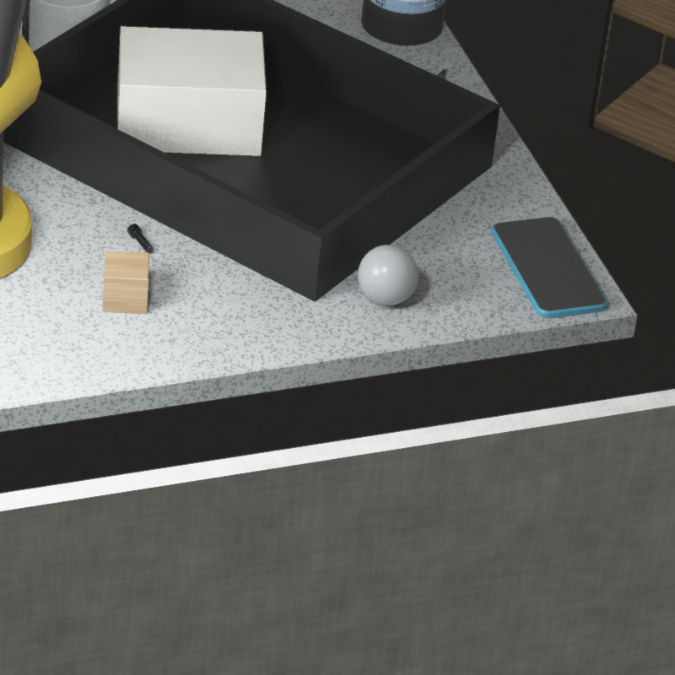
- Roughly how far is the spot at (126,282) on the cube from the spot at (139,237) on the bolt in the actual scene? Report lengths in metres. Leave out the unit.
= 0.11
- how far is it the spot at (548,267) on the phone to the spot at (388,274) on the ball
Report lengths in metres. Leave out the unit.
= 0.18
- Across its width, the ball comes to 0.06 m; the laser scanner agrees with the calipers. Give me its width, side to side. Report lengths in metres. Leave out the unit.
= 0.06
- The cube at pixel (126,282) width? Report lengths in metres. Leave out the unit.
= 0.04
